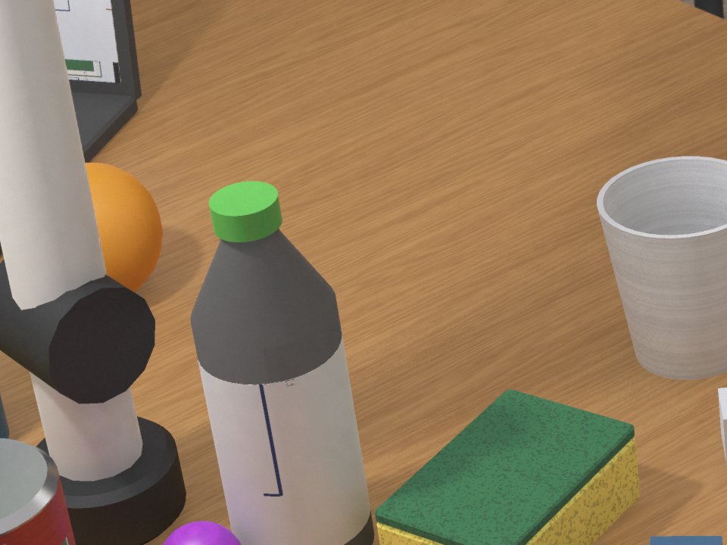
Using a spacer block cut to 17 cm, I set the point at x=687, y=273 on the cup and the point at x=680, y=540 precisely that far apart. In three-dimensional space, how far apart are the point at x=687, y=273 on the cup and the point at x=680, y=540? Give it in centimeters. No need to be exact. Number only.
17
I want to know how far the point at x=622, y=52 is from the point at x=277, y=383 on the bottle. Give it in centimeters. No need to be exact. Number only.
56
